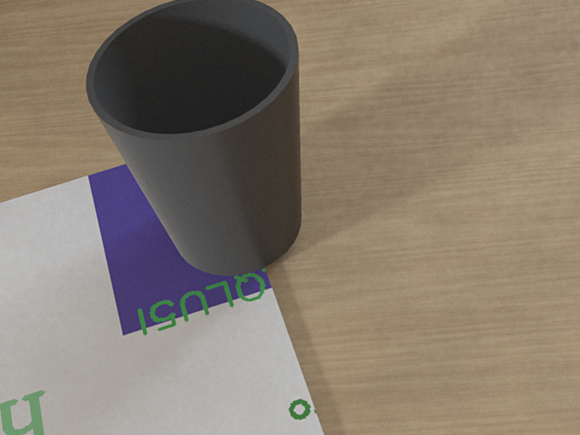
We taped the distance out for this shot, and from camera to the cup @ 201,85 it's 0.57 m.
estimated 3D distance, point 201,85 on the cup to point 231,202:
0.09 m
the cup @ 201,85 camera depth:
0.57 m
